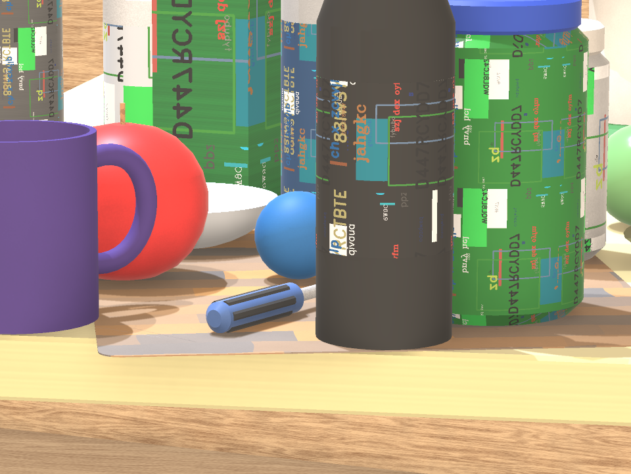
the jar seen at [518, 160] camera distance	1185 mm
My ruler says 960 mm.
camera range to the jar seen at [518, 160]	960 mm
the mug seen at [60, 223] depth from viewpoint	958 mm
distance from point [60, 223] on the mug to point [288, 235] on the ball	116 mm
